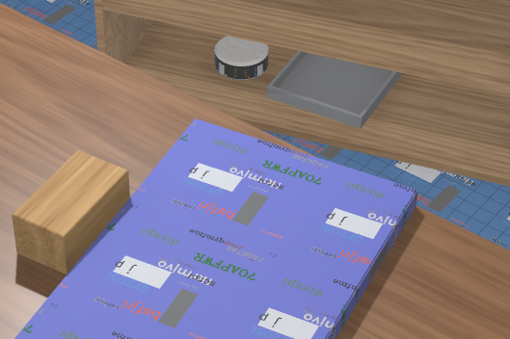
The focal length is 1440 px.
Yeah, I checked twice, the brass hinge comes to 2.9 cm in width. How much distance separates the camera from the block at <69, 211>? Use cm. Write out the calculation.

Actual size ≈ 4.2 cm
Endpoints: (41, 186), (99, 234)
Apparent size = √((99 − 41)² + (234 − 186)²) = 75 px
Distance from the camera = focal length × actual size ÷ apparent size = 1440 × 4.2 ÷ 75 = 80.6 cm
